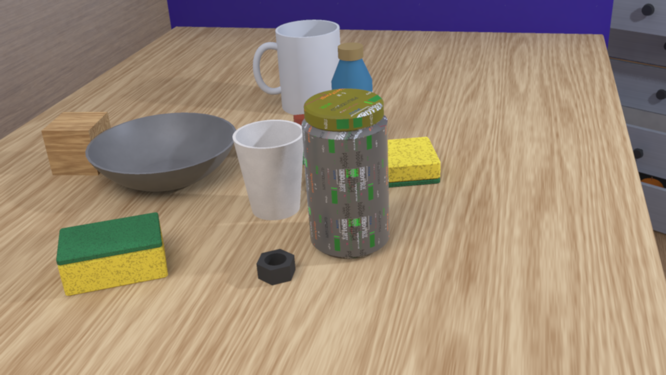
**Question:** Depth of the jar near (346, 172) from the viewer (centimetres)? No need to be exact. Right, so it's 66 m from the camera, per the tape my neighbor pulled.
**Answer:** That 66 m doesn't fit this picture. I'd estimate 66 centimetres.

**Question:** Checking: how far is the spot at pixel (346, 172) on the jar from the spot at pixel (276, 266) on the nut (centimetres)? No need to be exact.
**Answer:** roughly 11 centimetres

